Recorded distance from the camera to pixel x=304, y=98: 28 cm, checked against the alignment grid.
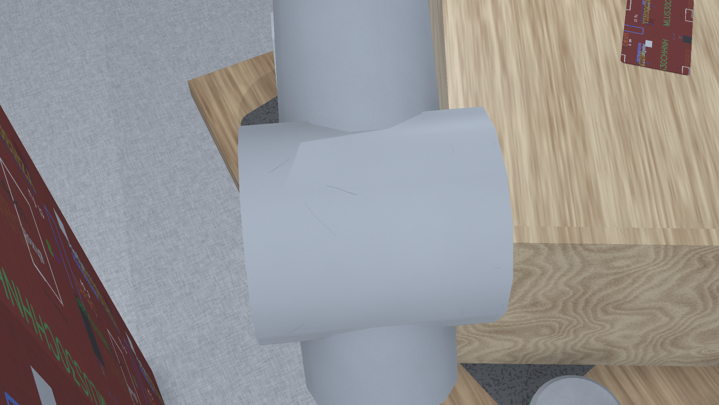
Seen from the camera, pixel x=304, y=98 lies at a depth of 28 cm.
